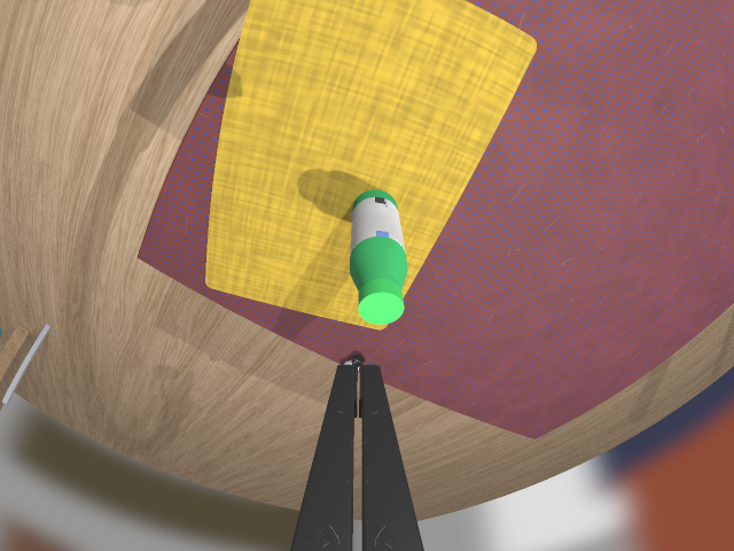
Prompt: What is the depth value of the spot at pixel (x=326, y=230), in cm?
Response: About 33.9 cm

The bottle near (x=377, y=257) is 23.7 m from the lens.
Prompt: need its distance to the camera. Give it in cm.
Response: I think there's been a mix-up: it looks like 23.7 cm, not 23.7 m.

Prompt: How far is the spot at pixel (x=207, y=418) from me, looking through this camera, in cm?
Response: About 212.2 cm

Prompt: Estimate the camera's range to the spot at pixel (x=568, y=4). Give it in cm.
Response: About 19.2 cm

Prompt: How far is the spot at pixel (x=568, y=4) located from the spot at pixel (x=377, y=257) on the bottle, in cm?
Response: About 27.2 cm

